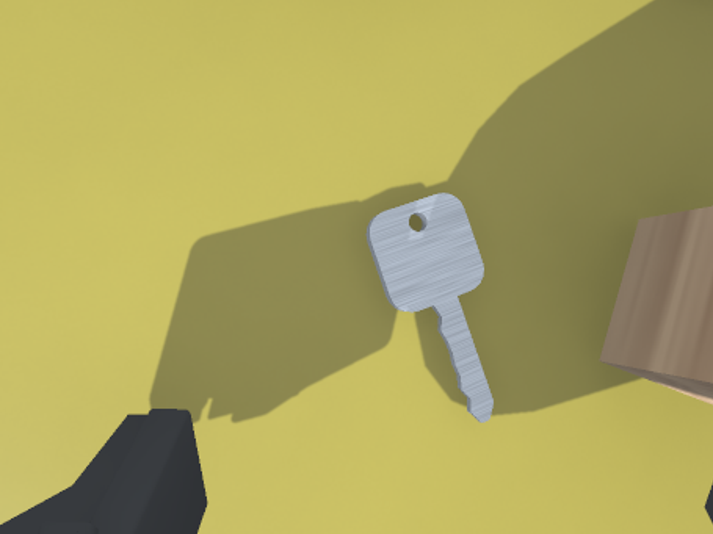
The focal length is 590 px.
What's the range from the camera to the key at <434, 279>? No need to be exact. 12cm.
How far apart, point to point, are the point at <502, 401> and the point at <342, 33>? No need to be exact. 9cm.
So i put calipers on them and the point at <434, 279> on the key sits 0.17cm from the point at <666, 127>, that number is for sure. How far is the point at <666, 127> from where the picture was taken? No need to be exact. 14cm.
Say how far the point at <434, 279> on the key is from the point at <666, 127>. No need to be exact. 0.17cm can't be right. It looks like about 7cm.
